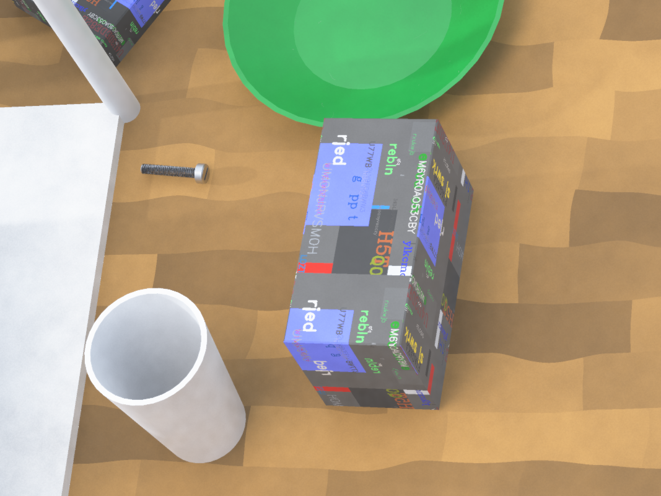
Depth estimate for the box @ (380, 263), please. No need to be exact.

Approximately 1.6 meters.

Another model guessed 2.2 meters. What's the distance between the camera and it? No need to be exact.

Approximately 1.6 meters.

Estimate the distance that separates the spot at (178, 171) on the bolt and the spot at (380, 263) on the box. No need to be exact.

Approximately 0.2 meters.

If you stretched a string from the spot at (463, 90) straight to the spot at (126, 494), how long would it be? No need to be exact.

Approximately 0.3 meters.

